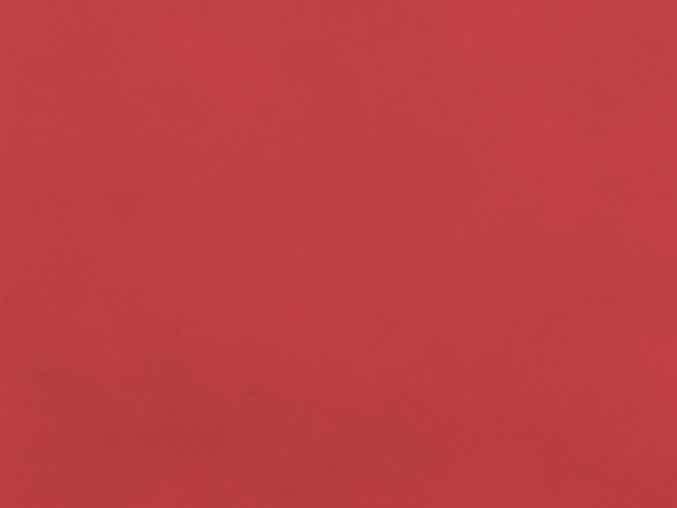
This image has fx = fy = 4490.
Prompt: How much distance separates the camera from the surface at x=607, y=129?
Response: 47.1 cm.

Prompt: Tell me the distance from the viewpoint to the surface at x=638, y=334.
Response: 48.5 cm.

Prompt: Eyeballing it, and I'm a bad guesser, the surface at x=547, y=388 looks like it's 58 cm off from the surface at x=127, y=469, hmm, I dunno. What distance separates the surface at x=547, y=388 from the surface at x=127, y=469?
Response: 5.2 cm.

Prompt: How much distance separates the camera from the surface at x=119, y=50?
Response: 47.9 cm.

